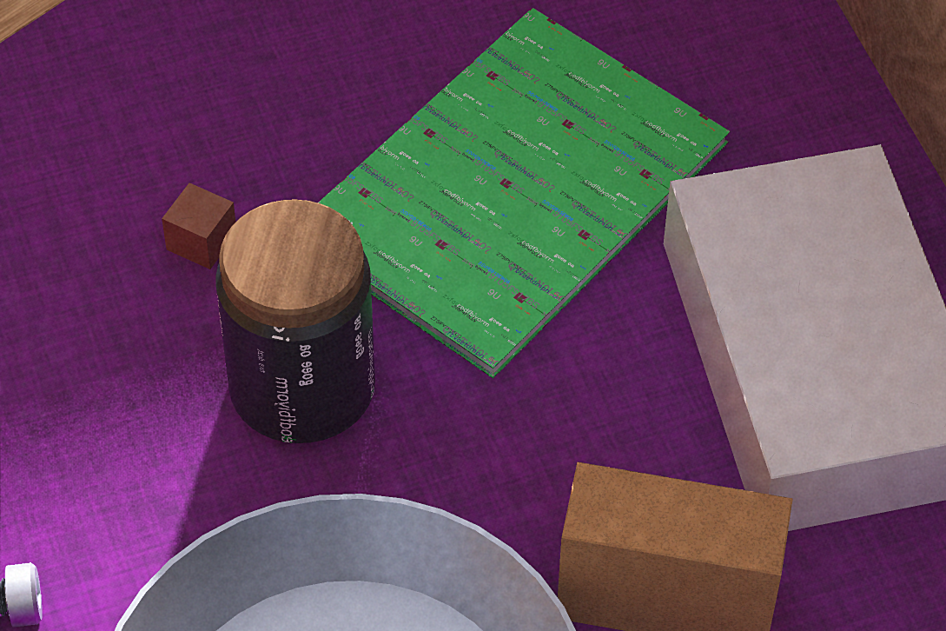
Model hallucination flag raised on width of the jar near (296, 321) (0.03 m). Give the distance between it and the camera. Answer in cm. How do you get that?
True span: about 7.7 cm
Edges: (220, 325), (372, 317)
Apparent span = sqrt((372 - 220)^2 + (325 - 317)^2) = 152 px
Focal length: about 2630 px
Depth = focal length * true span / apparent span = 2630 * 7.7 / 152 = 133.2 cm
